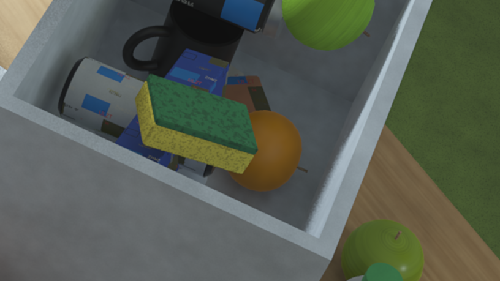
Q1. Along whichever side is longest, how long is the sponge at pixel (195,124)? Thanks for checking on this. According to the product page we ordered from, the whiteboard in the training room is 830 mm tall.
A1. 95 mm.

